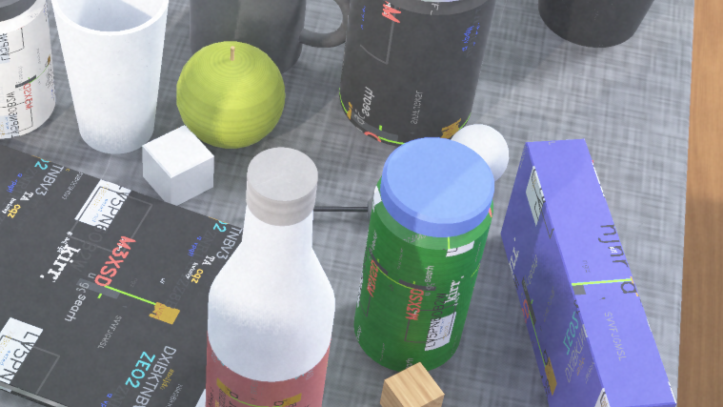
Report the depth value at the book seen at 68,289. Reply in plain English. The depth of the book seen at 68,289 is 83.2 centimeters.
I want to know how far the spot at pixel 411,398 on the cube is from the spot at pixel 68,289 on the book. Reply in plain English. The vector from the spot at pixel 411,398 on the cube to the spot at pixel 68,289 on the book has a length of 20.9 centimeters.
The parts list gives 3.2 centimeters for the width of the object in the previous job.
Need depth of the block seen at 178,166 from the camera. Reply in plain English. The scene depth at the block seen at 178,166 is 87 centimeters.
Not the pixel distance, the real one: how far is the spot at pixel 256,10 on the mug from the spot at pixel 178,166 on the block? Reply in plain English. The vector from the spot at pixel 256,10 on the mug to the spot at pixel 178,166 on the block has a length of 11.8 centimeters.
